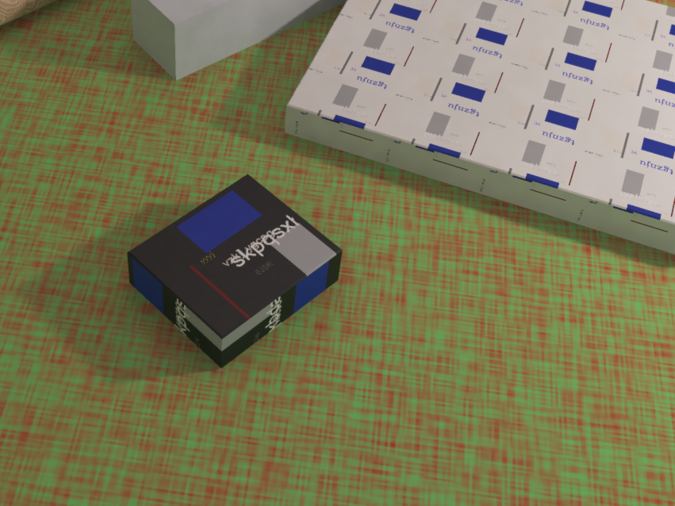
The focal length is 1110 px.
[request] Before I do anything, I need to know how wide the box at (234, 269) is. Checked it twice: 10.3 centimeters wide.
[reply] 10.3 centimeters
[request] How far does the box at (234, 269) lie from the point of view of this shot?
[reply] 66.3 centimeters from the camera.
